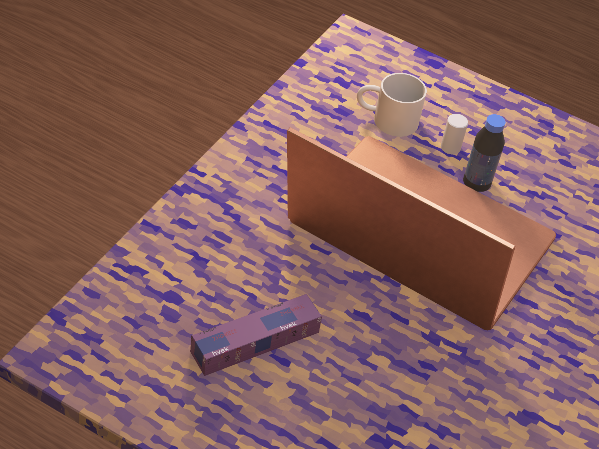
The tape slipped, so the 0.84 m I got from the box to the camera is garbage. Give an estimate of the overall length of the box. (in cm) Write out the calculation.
Depth ≈ 166.6 cm
Opposite edges: (194, 357), (317, 310)
Span in the image = √((317 - 194)² + (357 - 310)²) = 132 px
Focal length ≈ 1180 px
Real span = depth × span in the image / focal length = 166.6 × 132 / 1180 = 18.6 cm
